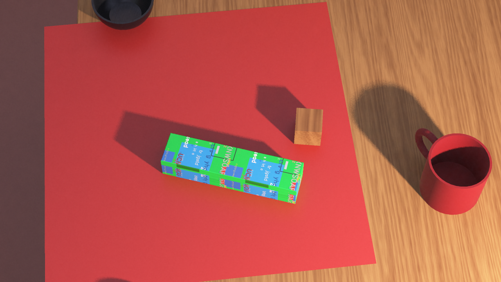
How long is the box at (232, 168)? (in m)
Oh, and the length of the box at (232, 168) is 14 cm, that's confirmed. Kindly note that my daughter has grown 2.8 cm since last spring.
0.14 metres.
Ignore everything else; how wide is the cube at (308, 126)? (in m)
0.03 metres.
